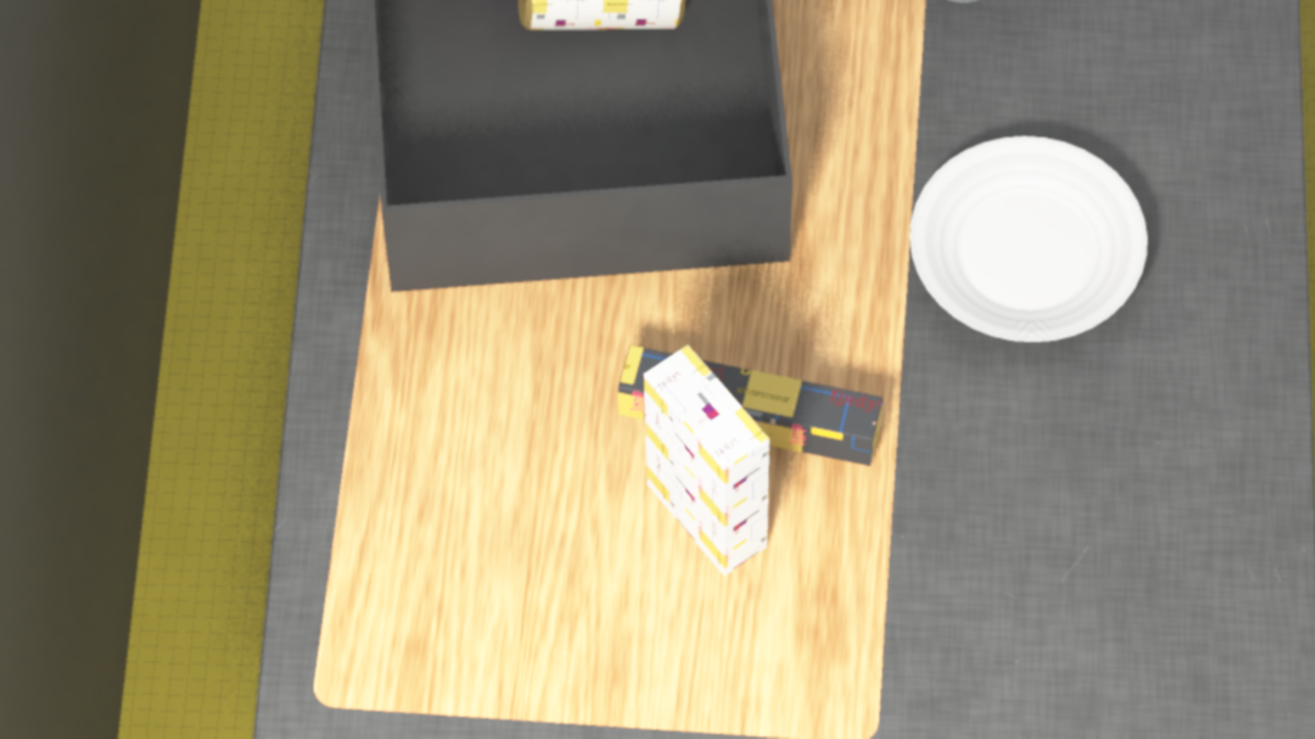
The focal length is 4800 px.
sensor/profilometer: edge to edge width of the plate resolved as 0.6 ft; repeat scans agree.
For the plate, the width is 0.6 ft.
